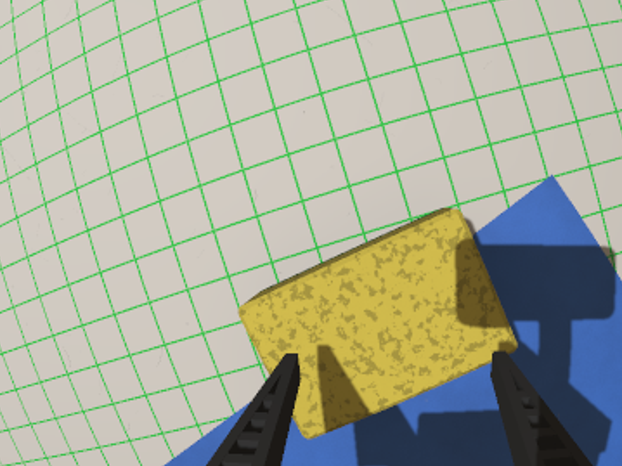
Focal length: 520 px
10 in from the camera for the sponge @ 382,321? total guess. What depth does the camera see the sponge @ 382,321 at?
~8.1 in
